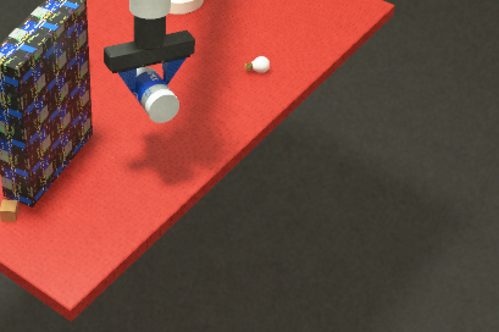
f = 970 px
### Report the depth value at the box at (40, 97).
4.9 feet

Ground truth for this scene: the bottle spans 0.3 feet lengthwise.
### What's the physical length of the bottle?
0.3 feet

